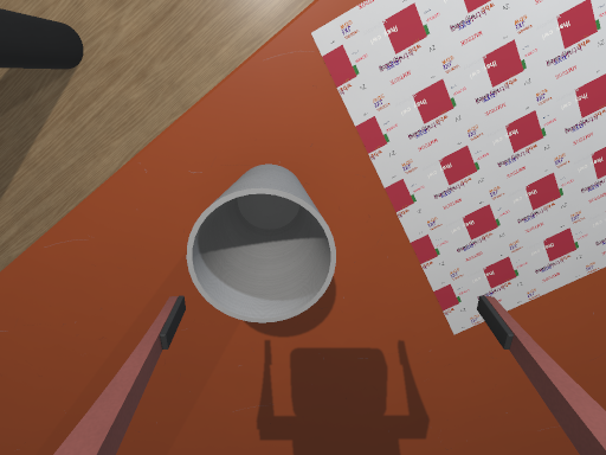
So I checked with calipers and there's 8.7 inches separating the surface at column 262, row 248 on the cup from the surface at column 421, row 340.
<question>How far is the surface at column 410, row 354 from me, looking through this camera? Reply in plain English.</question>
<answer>The camera is 17.4 inches from the surface at column 410, row 354.</answer>
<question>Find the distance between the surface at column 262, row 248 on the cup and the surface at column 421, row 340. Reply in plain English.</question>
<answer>I get 8.7 inches.</answer>
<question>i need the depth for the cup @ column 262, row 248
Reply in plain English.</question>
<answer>13.5 inches.</answer>
